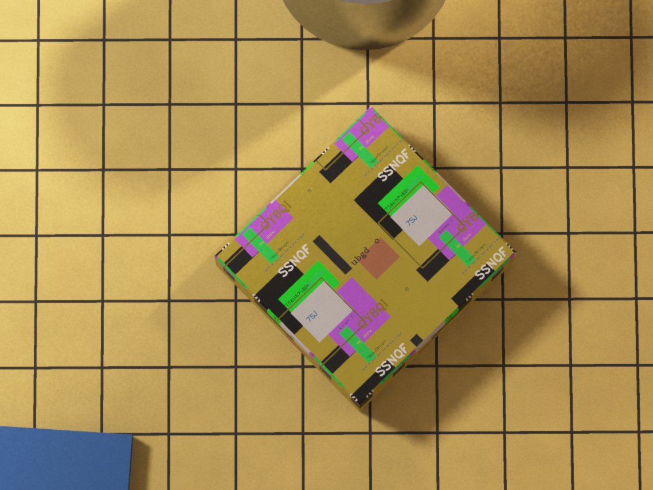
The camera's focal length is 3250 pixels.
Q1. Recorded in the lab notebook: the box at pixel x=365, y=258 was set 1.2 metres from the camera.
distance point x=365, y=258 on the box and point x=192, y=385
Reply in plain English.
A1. The 3D distance between point x=365, y=258 on the box and point x=192, y=385 comes to 0.08 metres.

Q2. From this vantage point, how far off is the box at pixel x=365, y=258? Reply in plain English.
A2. In camera coordinates, the box at pixel x=365, y=258 has a depth of 1.2 metres.

